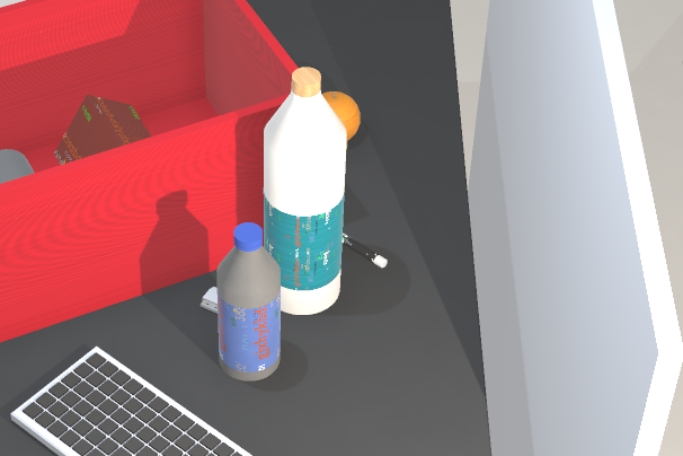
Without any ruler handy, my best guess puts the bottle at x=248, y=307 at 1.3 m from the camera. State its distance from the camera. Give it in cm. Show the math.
Actual size ≈ 6.5 cm
Edges: (218, 301), (280, 301)
Size in pixels = 280 − 218 = 62 px
Focal length ≈ 1710 px
Distance from the camera = focal length × actual size ÷ size in pixels = 1710 × 6.5 ÷ 62 = 179.3 cm
